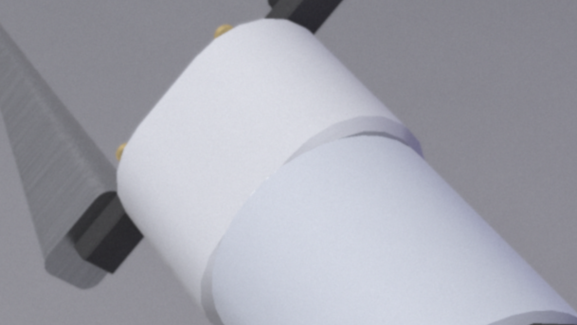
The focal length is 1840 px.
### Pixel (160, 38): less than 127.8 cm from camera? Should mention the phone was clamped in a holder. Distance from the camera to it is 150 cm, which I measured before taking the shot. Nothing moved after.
no

